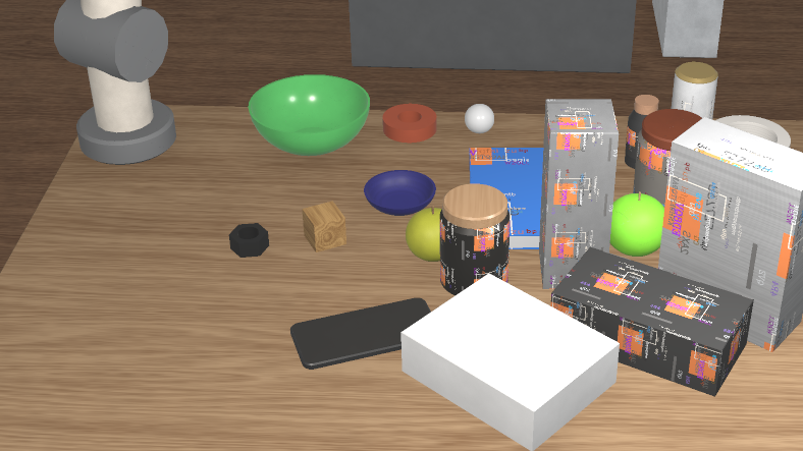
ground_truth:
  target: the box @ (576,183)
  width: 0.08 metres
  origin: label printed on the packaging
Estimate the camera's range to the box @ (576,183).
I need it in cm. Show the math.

Actual span = 8.0 cm (given)
Edges: (541, 192), (612, 195)
Apparent span = sqrt((612 - 541)**2 + (195 - 192)**2) = 71 px
Focal length ~ 1290 px
Distance from the camera = focal length * actual span / apparent span = 1290 * 8.0 / 71 = 145.4 cm
